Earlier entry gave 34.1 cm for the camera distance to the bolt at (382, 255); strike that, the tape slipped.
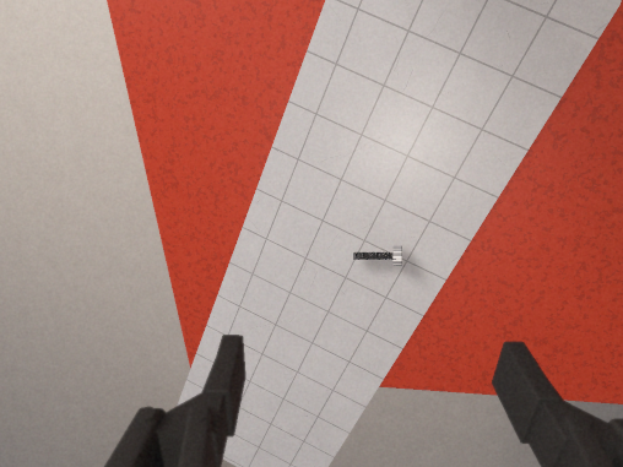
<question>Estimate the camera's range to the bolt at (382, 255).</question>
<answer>roughly 39 cm</answer>
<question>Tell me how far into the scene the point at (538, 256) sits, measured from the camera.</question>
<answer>roughly 37 cm</answer>
